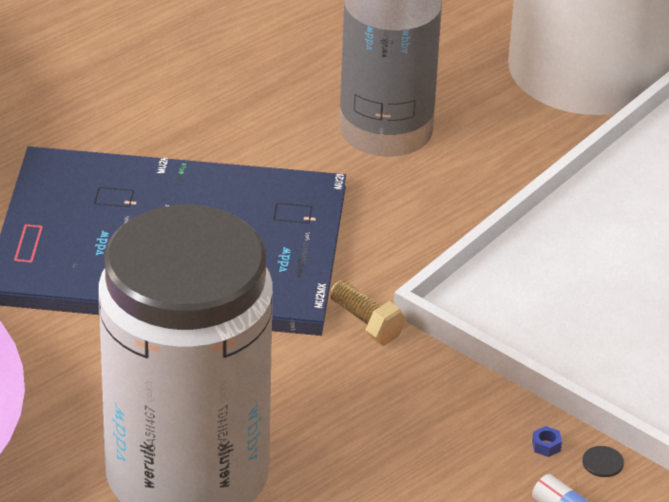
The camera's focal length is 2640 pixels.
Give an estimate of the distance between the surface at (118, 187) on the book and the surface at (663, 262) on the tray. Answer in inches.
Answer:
11.3
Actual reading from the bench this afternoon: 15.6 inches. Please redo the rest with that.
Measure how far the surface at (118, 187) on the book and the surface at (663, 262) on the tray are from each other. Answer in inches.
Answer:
15.6
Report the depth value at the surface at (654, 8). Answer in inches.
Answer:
77.6
